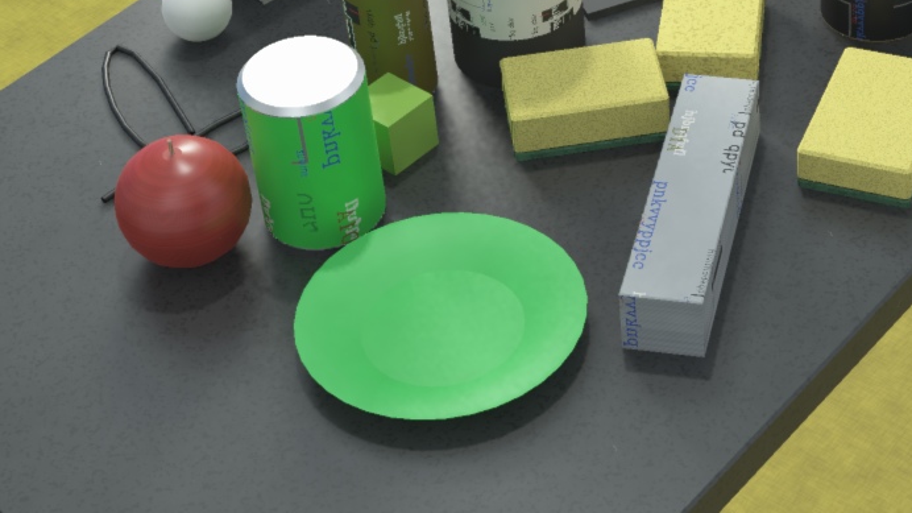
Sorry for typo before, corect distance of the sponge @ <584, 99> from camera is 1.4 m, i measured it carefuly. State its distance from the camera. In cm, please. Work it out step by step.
Depth: about 140.0 cm (given)
Answer: 140.0 cm
